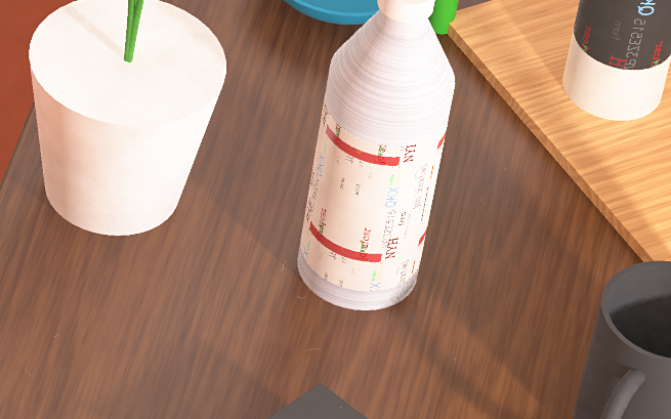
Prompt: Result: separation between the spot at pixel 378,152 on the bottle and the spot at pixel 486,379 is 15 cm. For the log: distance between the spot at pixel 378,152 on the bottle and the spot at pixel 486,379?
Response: 15 cm

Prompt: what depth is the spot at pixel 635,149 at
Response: 235 cm

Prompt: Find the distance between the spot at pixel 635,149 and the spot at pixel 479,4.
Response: 15 cm

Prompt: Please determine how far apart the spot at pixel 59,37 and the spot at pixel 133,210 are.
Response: 11 cm

